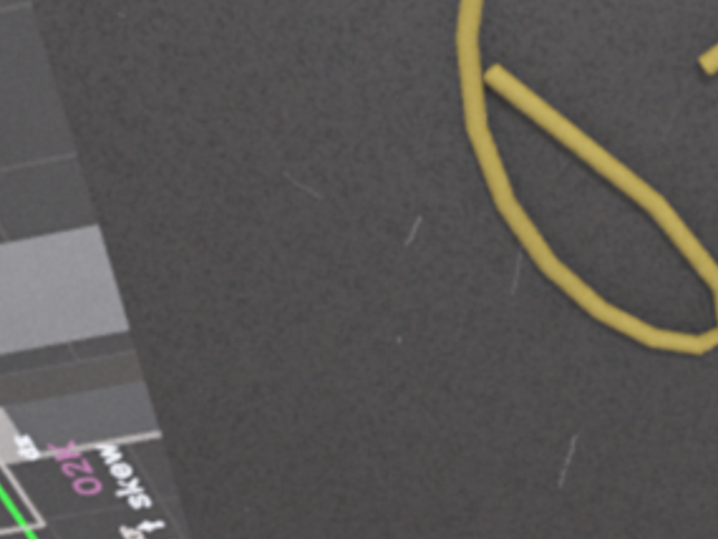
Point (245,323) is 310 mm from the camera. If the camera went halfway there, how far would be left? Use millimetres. 155 mm.
